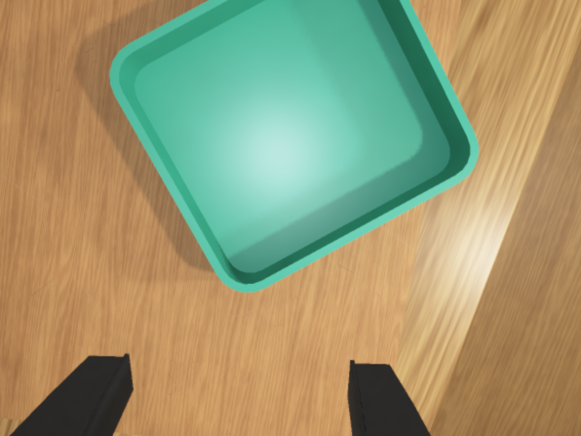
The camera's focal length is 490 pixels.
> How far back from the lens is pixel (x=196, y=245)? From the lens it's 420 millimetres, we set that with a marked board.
420 millimetres.
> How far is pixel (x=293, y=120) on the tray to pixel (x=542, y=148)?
1120 millimetres.
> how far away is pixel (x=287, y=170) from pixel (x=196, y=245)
100 millimetres.
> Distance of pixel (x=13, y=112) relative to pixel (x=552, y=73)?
452 millimetres.
